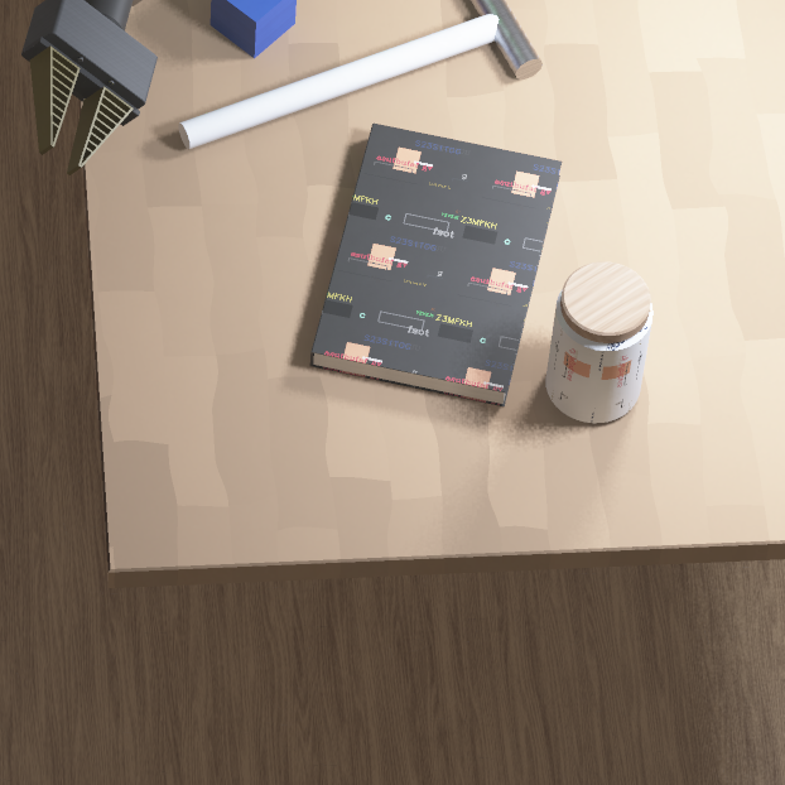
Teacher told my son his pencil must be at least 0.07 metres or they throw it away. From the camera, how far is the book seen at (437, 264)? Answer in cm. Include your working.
Real size ≈ 17.1 cm
Edge pixels: (340, 240), (533, 287)
Size in pixels = sqrt((533 - 340)^2 + (287 - 240)^2) = 199 px
Focal length ≈ 5180 px
Distance from the camera = focal length * real size / size in pixels = 5180 * 17.1 / 199 = 445.1 cm
